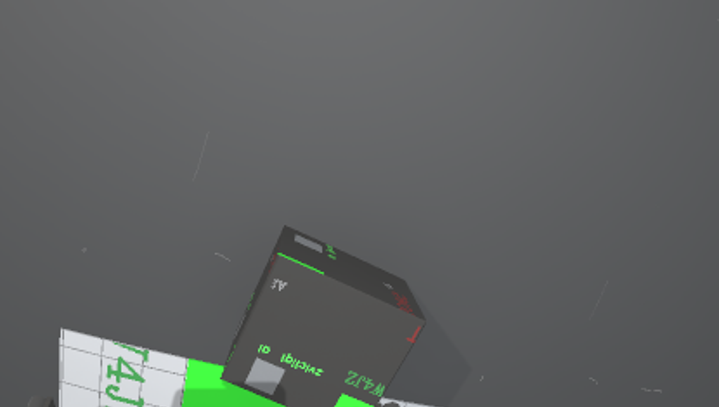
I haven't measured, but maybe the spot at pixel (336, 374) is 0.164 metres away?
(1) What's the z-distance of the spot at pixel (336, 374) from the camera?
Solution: Maybe 0.19 metres.
